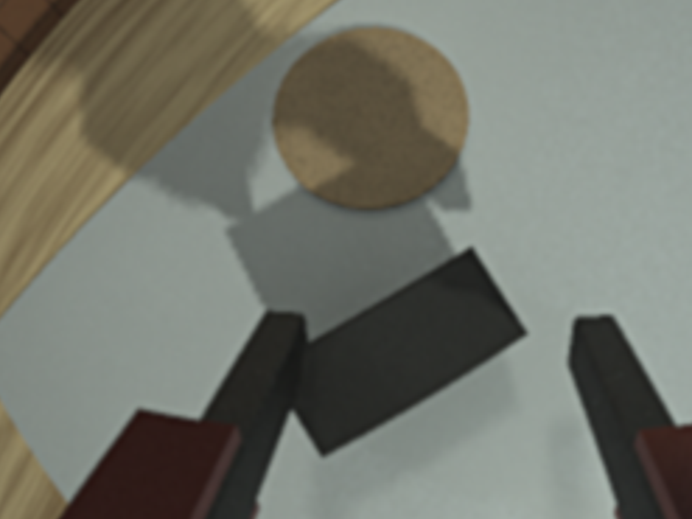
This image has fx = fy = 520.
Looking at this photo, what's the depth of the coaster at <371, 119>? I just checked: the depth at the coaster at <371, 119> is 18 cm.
18 cm
